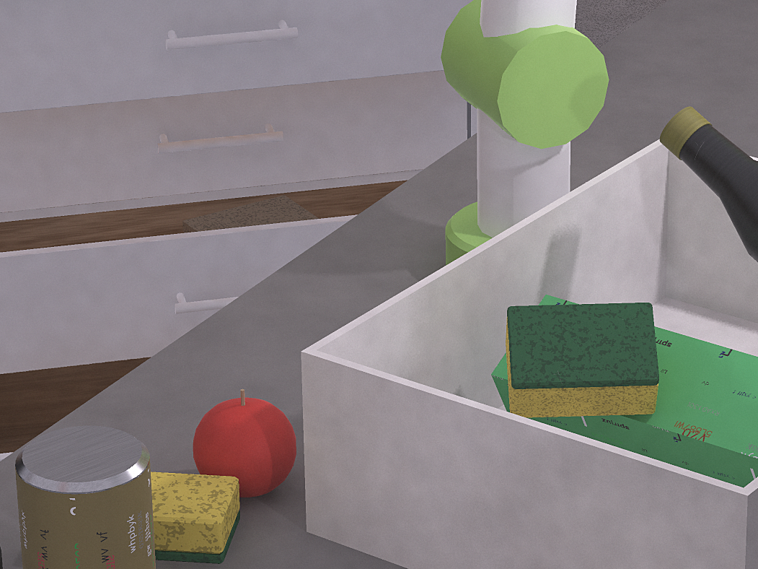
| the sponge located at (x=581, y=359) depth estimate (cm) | 180 |
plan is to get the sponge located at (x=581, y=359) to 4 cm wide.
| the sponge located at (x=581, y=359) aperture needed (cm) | 9 |
